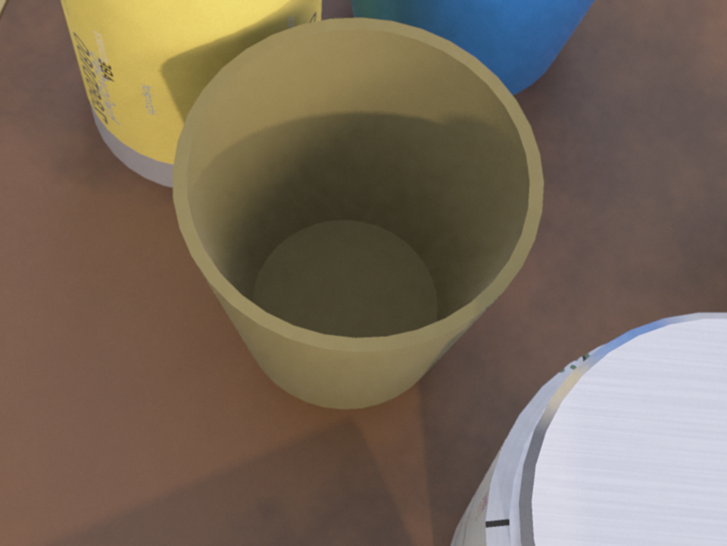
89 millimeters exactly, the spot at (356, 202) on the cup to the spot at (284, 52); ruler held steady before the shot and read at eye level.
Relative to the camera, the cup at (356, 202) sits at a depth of 469 millimeters.
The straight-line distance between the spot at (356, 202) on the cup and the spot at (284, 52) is 89 millimeters.
